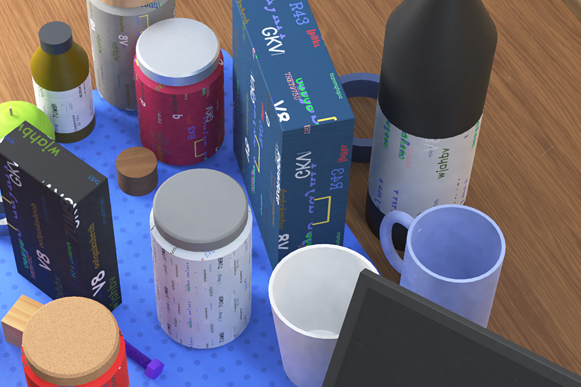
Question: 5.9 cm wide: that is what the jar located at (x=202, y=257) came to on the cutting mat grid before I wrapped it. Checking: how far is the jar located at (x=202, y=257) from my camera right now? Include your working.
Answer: Actual span = 5.9 cm, as given
Edge pixels: (152, 258), (251, 258)
Span in pixels = 251 − 152 = 99 px
Focal length ≈ 1390 px
Depth = focal length × actual span ÷ span in pixels = 1390 × 5.9 ÷ 99 = 82.8 cm
